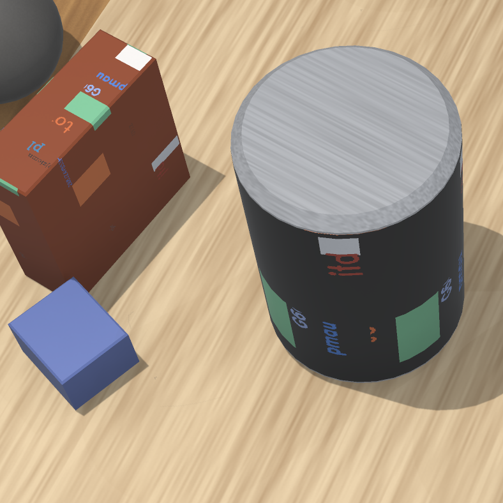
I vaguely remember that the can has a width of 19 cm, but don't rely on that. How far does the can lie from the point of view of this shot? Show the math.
Physical size ≈ 7.2 cm
Opposite edges: (245, 215), (463, 212)
Size in pixels = sqrt((463 - 245)^2 + (215 - 212)^2) = 218 px
Focal length ≈ 1480 px
Distance from the camera = focal length * physical size / size in pixels = 1480 * 7.2 / 218 = 48.9 cm
